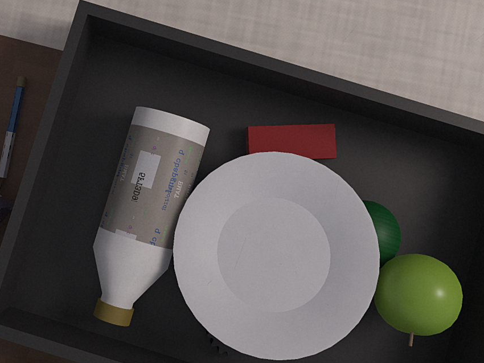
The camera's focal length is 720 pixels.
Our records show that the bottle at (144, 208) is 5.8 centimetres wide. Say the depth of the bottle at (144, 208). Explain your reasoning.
Real size = 5.8 cm (from the question)
Endpoints: (104, 207), (175, 228)
Size in the image = √((175 − 104)² + (228 − 207)²) = 74 px
Depth = focal length × real size / size in the image = 720 × 5.8 / 74 = 56.4 cm
